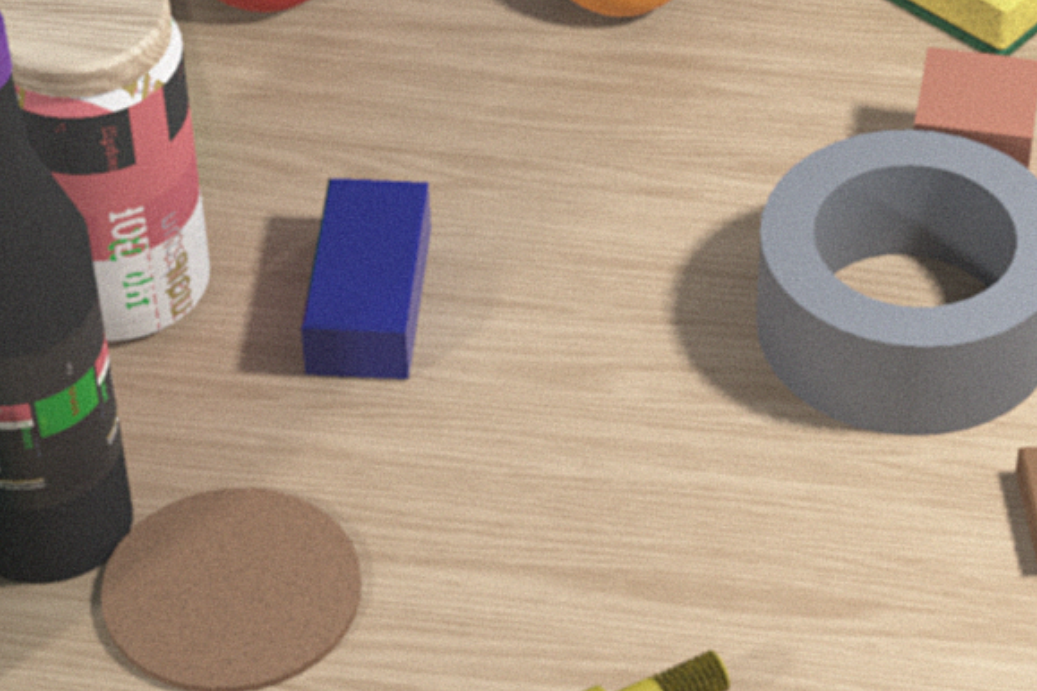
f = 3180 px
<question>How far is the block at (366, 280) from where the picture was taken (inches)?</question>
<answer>approx. 46.8 inches</answer>
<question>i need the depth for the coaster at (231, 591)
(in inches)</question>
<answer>approx. 43.8 inches</answer>
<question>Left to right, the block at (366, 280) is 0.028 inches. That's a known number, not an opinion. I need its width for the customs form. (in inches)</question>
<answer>Roughly 1.6 inches. The 0.028 inches figure must have the wrong number or unit.</answer>
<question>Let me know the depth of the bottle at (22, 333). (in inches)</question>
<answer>approx. 40.6 inches</answer>
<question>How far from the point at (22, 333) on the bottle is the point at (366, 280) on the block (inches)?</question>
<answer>approx. 7.3 inches</answer>
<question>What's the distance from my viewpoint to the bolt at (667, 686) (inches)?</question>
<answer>approx. 42.1 inches</answer>
